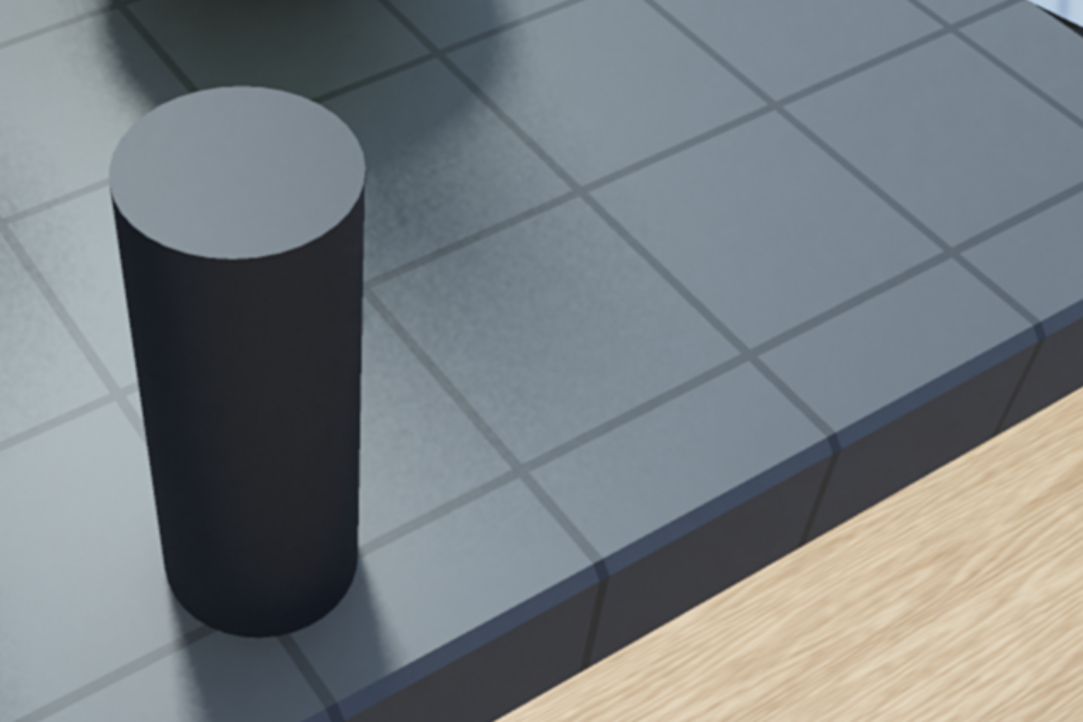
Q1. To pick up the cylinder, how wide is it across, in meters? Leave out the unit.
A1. 0.03

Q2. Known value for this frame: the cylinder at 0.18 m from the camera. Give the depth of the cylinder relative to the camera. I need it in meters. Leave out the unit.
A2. 0.18

